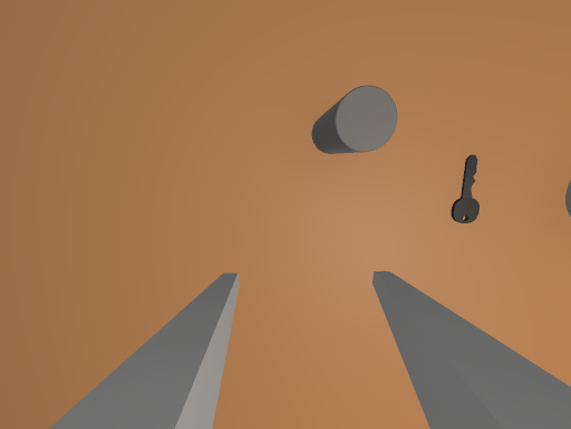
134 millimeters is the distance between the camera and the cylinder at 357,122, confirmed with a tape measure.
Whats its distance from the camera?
134 millimeters
